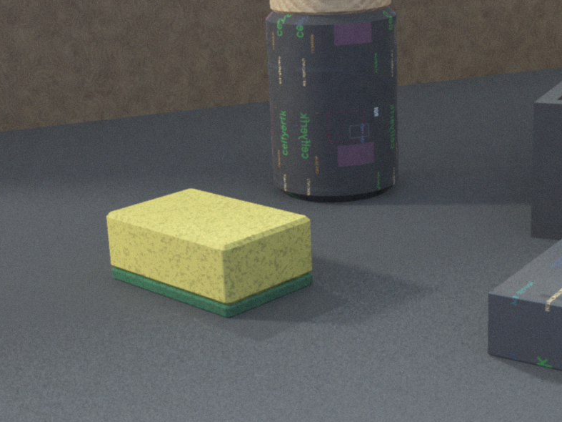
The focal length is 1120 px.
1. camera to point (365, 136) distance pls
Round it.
68 cm
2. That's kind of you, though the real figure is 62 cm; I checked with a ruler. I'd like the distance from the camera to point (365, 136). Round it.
62 cm
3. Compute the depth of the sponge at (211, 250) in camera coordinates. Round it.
47 cm
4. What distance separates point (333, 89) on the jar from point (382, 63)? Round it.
3 cm
